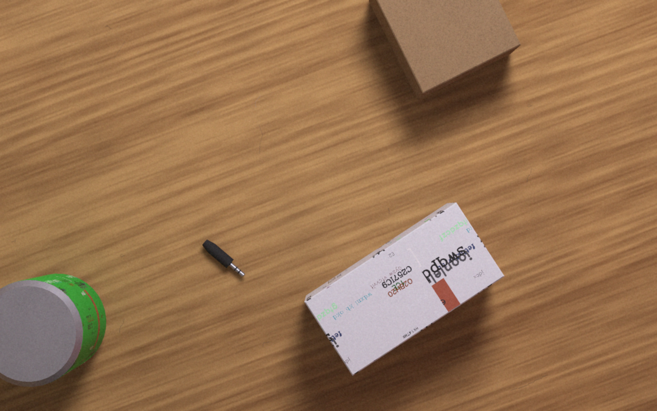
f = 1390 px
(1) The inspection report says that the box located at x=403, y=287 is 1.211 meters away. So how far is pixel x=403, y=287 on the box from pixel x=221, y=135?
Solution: about 0.236 meters
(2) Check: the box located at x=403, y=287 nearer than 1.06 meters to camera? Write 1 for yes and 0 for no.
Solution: 0
